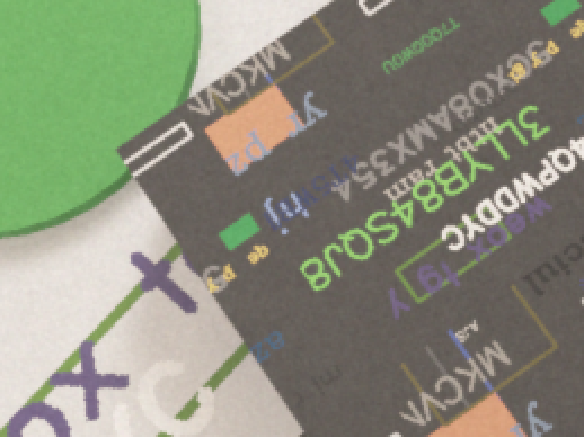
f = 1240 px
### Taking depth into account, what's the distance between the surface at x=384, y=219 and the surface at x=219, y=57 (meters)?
0.064 m

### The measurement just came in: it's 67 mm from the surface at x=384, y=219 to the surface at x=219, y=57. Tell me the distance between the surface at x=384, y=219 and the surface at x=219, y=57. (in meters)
0.067 m

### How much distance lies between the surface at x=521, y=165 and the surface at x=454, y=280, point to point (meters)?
0.026 m

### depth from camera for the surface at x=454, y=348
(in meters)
0.23 m

